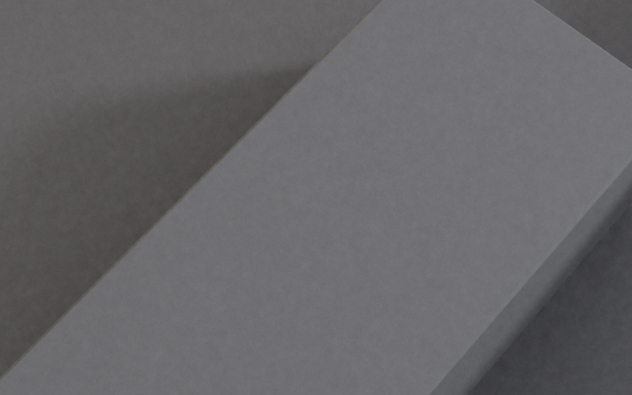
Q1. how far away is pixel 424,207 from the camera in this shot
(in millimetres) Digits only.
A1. 386

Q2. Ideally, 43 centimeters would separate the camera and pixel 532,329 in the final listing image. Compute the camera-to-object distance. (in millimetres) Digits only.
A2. 428

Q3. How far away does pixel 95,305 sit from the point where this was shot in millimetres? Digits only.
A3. 370

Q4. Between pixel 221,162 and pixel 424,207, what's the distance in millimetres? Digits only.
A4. 45

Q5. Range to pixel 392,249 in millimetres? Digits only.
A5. 381

